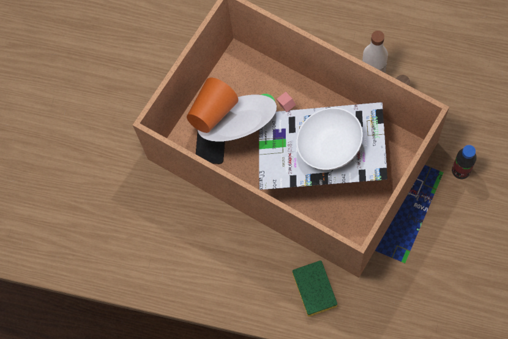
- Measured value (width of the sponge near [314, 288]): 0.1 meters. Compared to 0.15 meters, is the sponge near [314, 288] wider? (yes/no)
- No
